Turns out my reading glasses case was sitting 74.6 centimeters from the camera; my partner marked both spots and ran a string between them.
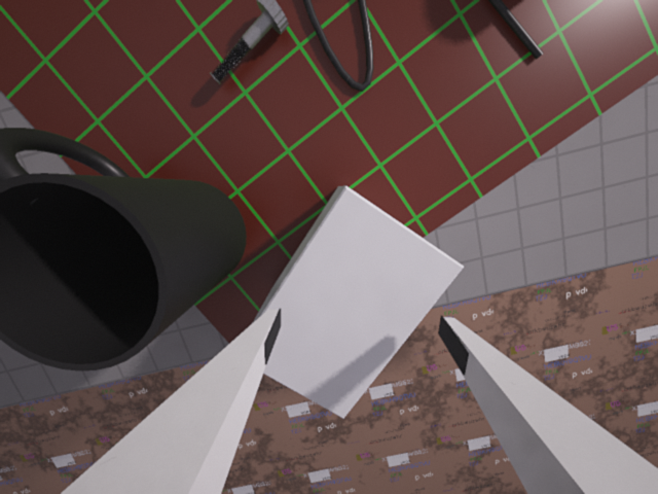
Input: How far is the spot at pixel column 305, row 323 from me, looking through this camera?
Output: 11.8 centimeters
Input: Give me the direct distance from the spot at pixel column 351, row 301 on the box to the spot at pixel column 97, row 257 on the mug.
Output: 14.5 centimeters
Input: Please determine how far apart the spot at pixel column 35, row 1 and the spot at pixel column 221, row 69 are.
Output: 12.2 centimeters
